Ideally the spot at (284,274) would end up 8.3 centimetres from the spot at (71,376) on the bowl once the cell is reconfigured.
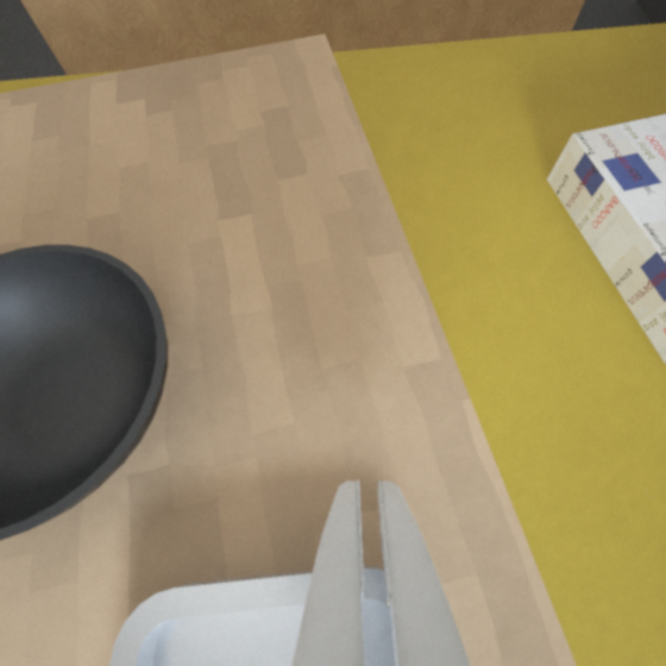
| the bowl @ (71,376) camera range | 15.9 centimetres. |
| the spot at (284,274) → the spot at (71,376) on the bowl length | 9.2 centimetres. |
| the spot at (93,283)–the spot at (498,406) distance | 16 centimetres. |
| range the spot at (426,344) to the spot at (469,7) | 54.4 centimetres. |
